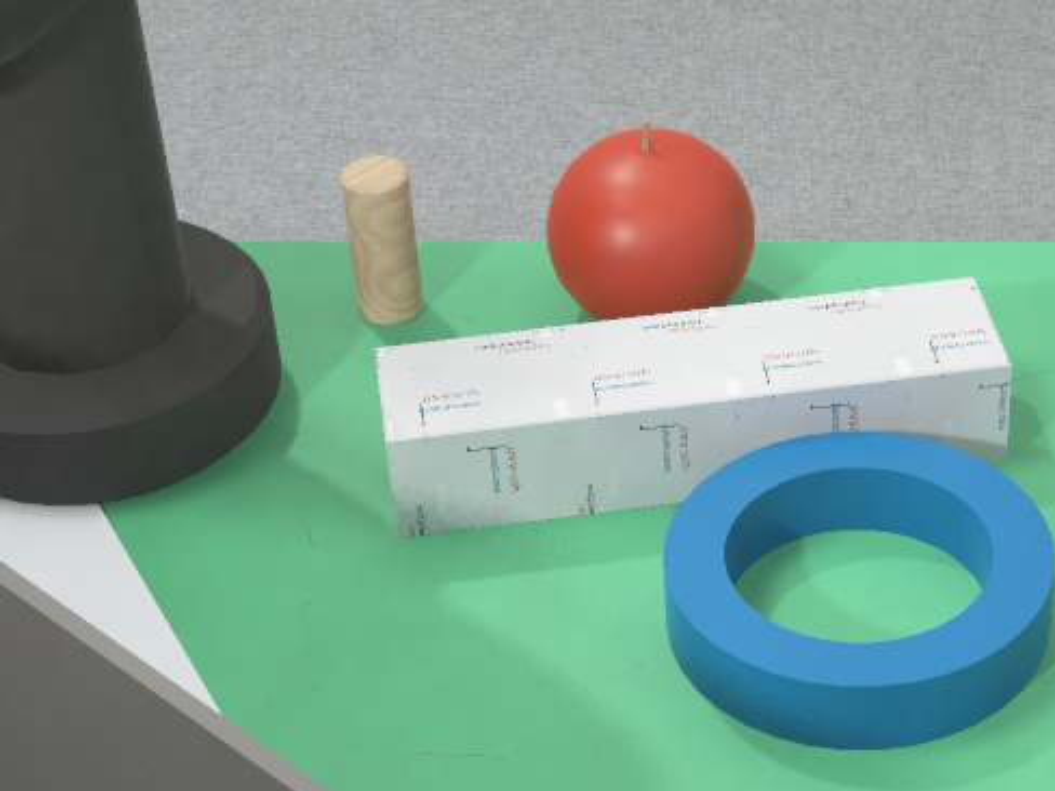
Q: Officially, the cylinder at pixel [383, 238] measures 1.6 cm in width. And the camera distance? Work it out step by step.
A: Actual size ~ 1.6 cm (your figure)
Endpoints: (351, 244), (413, 235)
Size in pixels = sqrt((413 - 351)**2 + (244 - 235)**2) = 63 px
Focal length ~ 2640 px
Distance = focal length * actual size / size in pixels = 2640 * 1.6 / 63 = 67.0 cm
